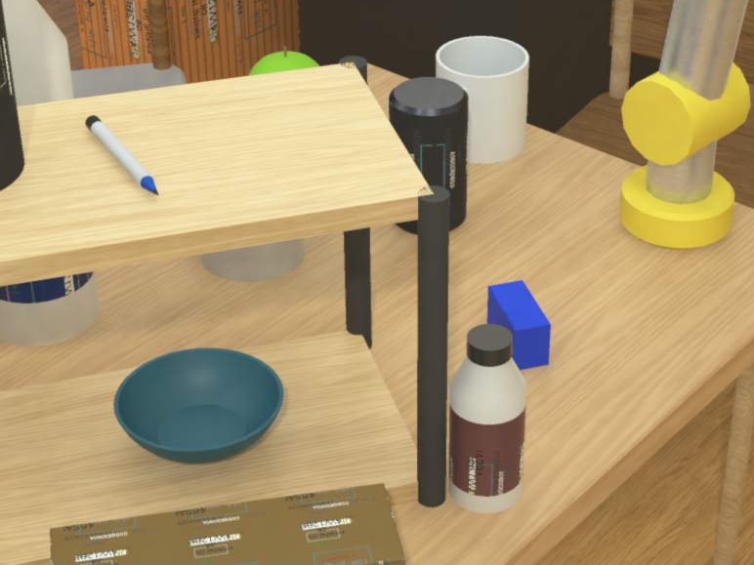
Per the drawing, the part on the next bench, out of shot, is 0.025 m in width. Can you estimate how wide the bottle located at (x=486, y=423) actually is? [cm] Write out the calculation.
Depth ≈ 113.1 cm
Edges: (449, 418), (524, 419)
Size in pixels = sqrt((524 - 449)^2 + (419 - 418)^2) = 75 px
Focal length ≈ 1710 px
Real size = depth * size in pixels / focal length = 113.1 * 75 / 1710 = 5.0 cm
